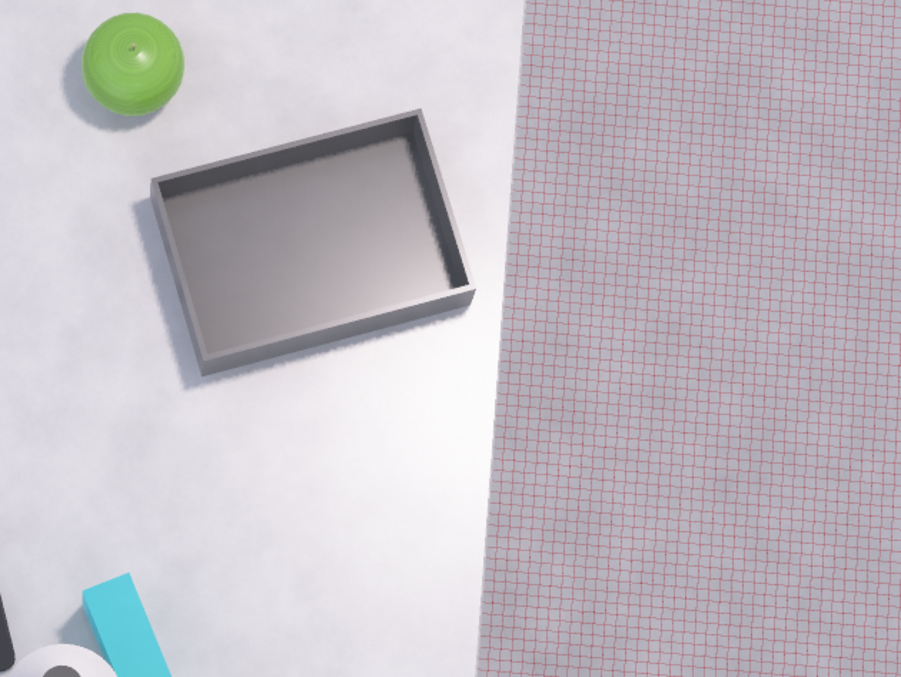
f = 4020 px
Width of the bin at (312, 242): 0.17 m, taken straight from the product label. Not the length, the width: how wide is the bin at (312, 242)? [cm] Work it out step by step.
Real span ≈ 17.0 cm (given)
Answer: 17.0 cm
